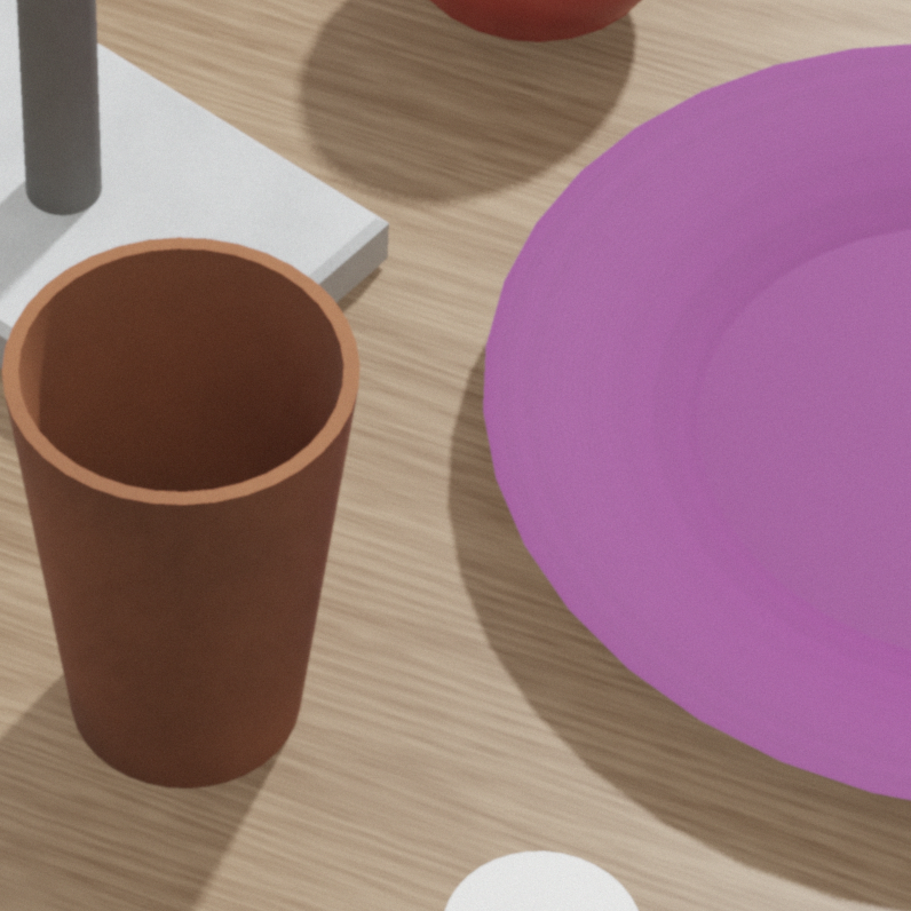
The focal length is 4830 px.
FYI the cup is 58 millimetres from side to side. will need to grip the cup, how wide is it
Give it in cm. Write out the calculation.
True span = 5.8 cm (from the question)
No estimate is needed, so the answer is 5.8 cm.
